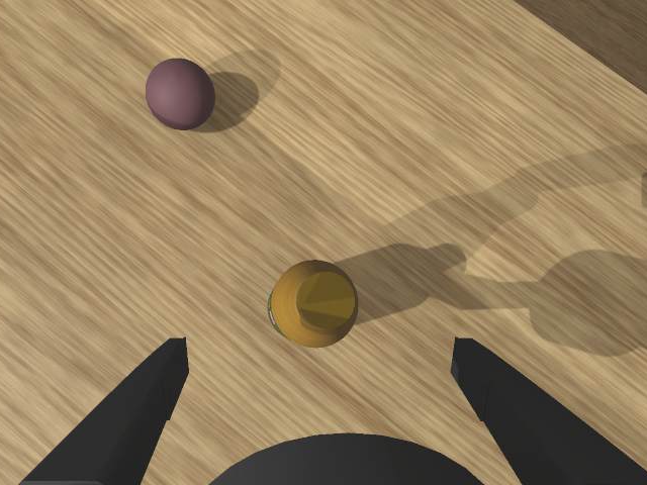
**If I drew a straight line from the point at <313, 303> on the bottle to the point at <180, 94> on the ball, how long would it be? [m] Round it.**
0.2

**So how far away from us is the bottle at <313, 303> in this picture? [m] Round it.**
0.21

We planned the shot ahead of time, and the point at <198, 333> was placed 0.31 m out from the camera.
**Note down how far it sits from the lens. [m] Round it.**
0.31

